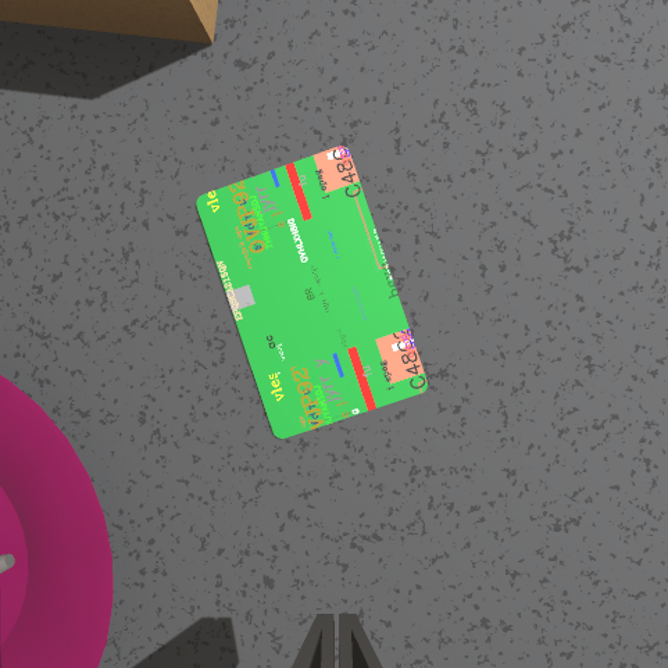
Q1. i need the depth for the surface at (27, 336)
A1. 191 millimetres

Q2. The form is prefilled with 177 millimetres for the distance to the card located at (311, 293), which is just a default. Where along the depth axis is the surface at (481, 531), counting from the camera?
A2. 184 millimetres

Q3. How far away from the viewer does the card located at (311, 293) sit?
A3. 185 millimetres

